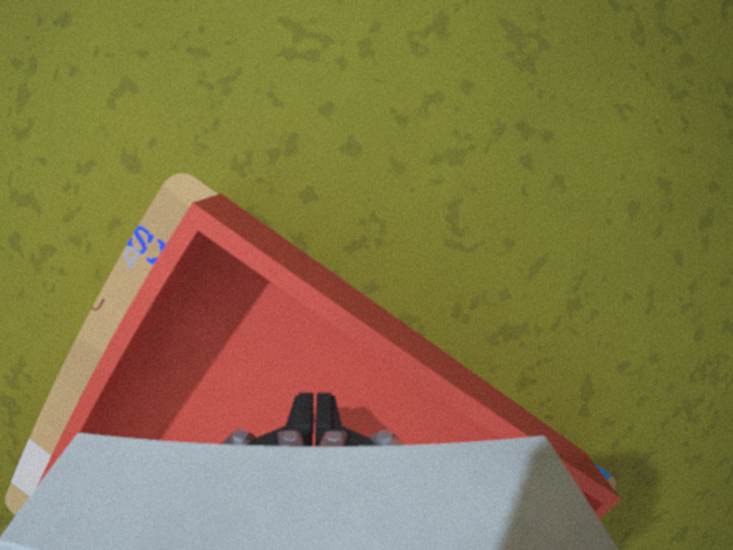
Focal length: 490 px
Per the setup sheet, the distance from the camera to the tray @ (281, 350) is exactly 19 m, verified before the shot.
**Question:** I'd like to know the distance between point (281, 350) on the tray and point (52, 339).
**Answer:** 10.7 centimeters

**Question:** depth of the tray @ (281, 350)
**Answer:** 19 m can't be right. It looks like about 19.3 centimeters.

